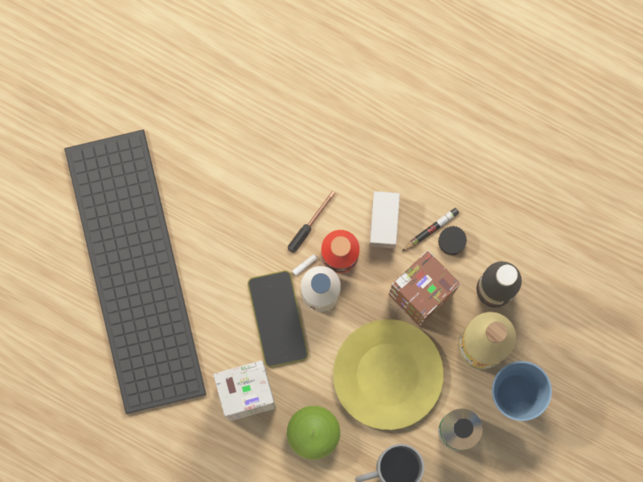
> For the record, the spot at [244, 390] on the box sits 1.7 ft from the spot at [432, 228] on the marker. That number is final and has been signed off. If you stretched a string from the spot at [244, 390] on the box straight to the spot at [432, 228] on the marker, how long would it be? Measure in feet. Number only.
1.7
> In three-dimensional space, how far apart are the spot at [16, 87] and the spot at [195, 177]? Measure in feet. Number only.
1.2
